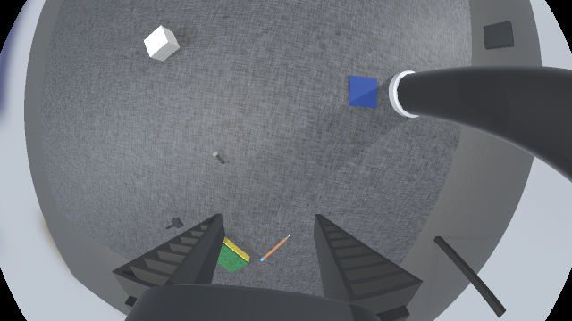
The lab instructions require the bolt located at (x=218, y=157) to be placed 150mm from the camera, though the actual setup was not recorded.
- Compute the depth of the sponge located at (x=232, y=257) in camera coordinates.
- roughly 368mm
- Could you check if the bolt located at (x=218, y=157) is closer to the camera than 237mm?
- no
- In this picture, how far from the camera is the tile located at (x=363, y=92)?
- roughly 298mm
